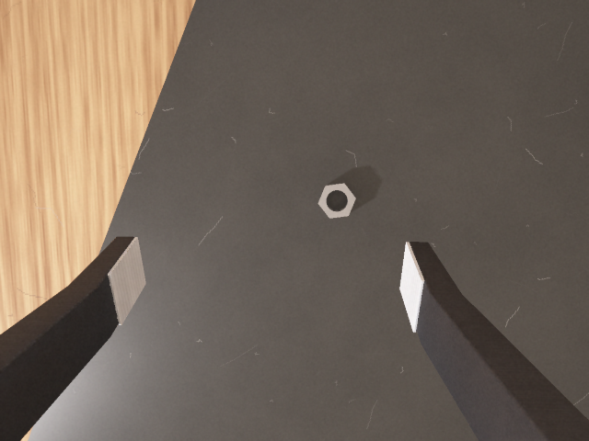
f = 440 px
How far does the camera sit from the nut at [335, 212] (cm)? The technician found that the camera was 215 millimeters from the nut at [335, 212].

21.5 centimetres

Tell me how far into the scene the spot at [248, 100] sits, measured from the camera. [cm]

22.1 centimetres

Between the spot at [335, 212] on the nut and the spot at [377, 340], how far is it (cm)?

7.2 centimetres

